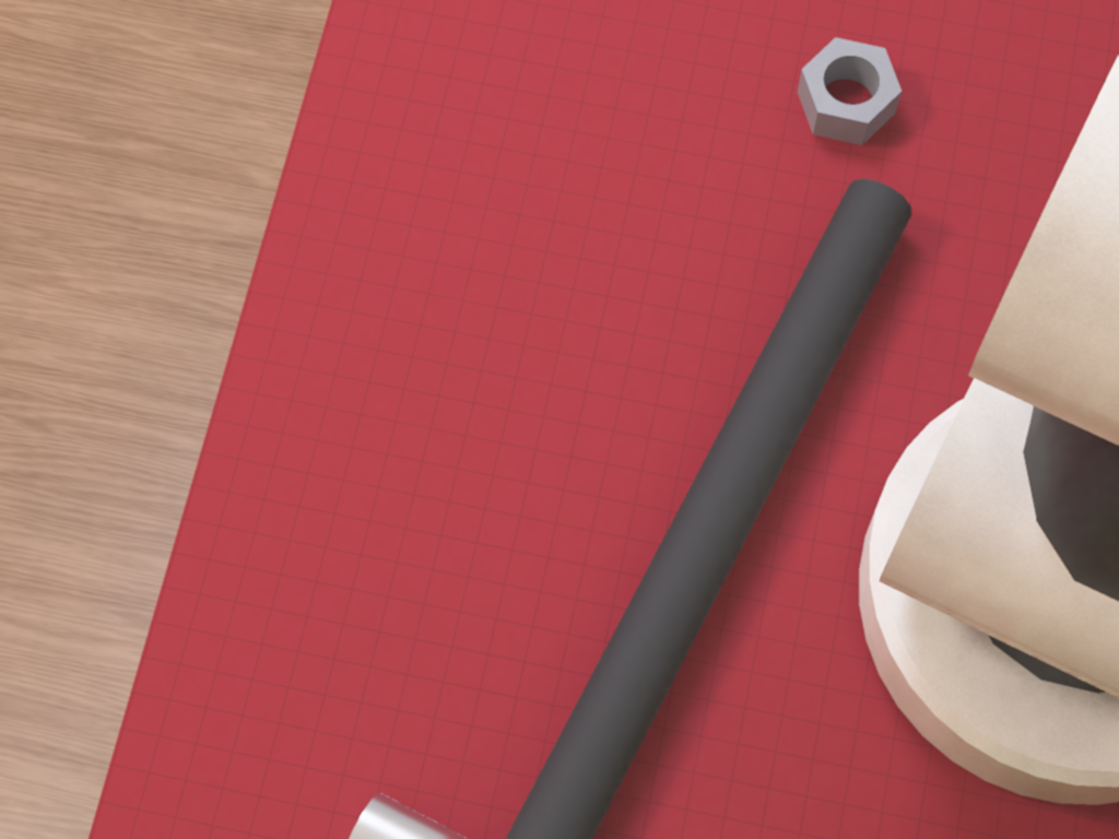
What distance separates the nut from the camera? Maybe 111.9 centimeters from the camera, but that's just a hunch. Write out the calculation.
Physical span ≈ 3.6 cm
Edges: (800, 80), (897, 102)
Apparent span = sqrt((897 - 800)^2 + (102 - 80)^2) = 99 px
Focal length ≈ 2260 px
Depth = focal length * physical span / apparent span = 2260 * 3.6 / 99 = 82.2 cm
